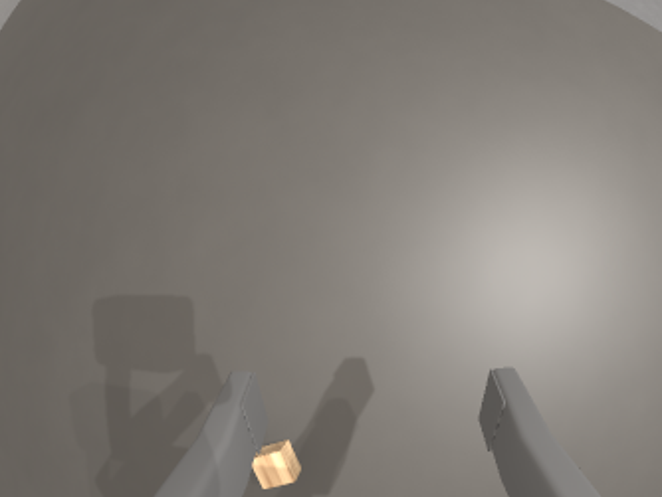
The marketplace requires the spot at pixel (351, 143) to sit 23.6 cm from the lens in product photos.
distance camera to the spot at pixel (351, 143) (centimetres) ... 24.2
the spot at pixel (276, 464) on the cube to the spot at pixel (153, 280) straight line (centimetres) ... 15.3
